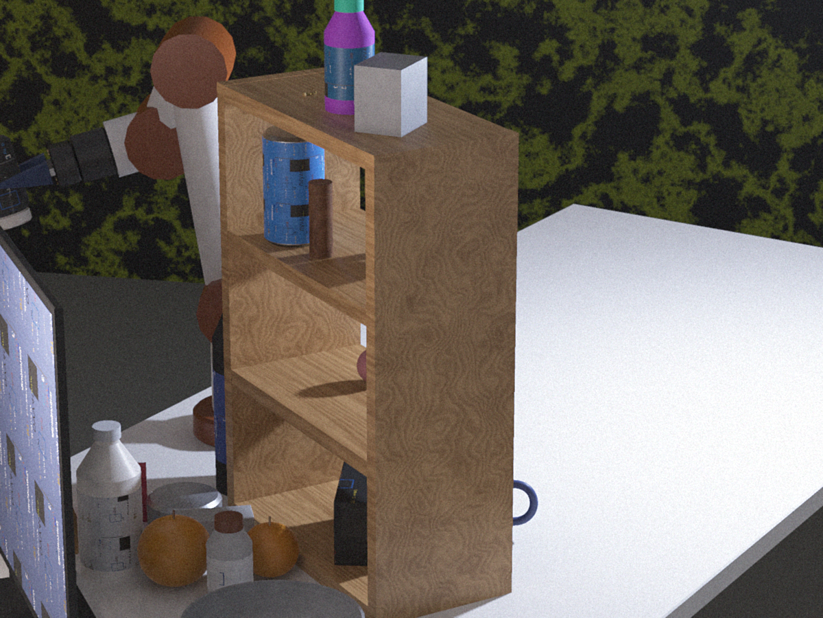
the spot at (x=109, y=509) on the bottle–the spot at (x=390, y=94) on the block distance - 0.55 metres.
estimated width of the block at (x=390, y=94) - 0.08 metres.
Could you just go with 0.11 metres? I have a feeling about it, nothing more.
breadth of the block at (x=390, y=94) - 0.08 metres.
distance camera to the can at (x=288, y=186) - 2.62 metres.
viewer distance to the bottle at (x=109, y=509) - 2.62 metres.
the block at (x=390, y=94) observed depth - 2.44 metres.
